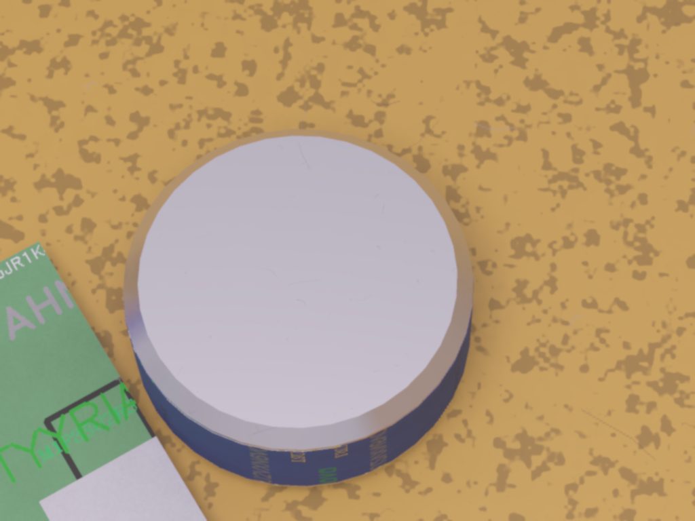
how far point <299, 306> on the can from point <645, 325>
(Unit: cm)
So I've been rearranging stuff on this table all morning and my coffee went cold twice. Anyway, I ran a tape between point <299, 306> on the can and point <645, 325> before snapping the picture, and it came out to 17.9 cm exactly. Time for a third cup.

Point <299, 306> on the can and point <645, 325> are 17.9 centimetres apart.

